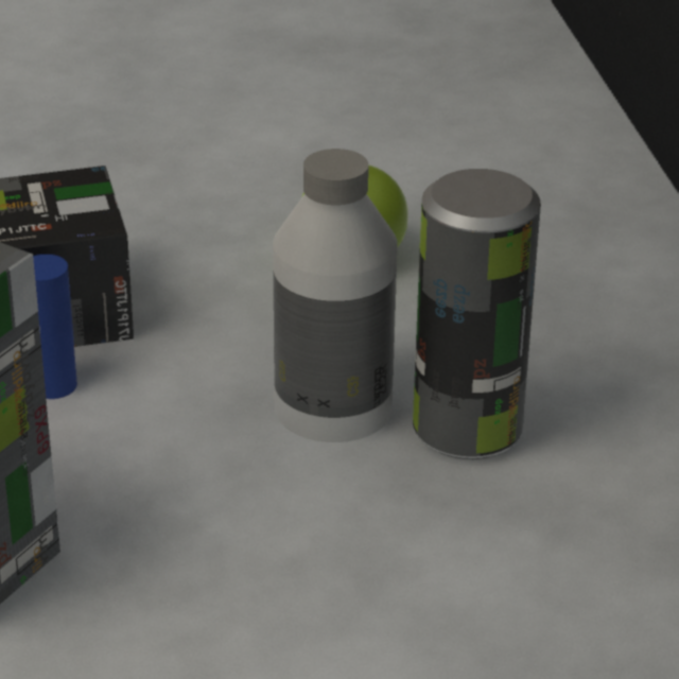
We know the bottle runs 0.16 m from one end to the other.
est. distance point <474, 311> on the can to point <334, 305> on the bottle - 0.07 m
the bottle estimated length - 0.16 m
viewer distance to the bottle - 0.98 m
